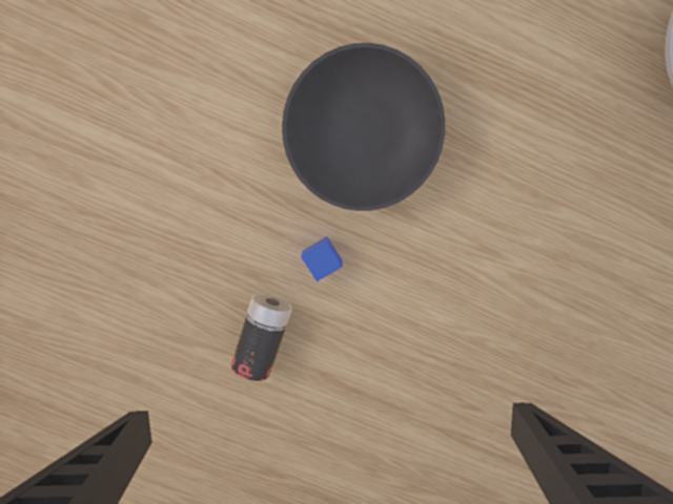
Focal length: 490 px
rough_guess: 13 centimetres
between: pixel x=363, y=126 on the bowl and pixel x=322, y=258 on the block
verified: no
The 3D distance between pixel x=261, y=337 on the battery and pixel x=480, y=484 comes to 24.6 centimetres.
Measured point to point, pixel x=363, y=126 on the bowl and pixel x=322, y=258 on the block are 10.4 centimetres apart.
